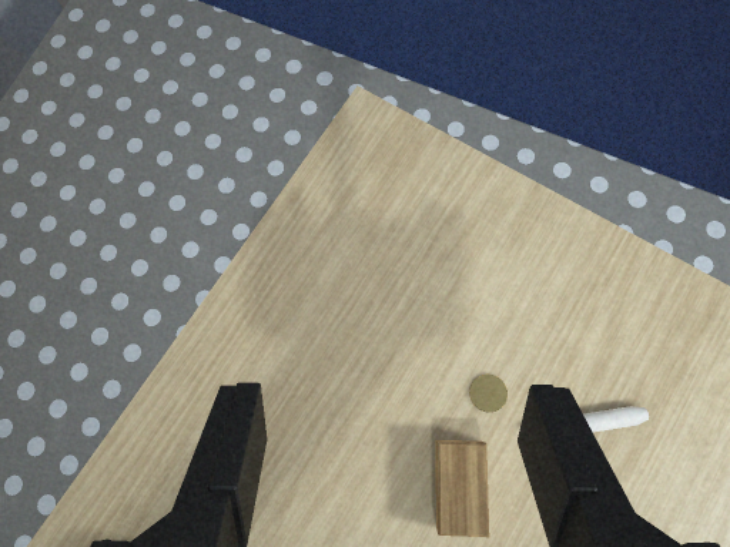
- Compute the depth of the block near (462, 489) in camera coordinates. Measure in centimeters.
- ~30.5cm
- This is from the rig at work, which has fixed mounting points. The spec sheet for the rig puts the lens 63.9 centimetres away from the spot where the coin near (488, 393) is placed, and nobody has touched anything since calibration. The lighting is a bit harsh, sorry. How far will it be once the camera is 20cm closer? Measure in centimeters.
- 43.9cm
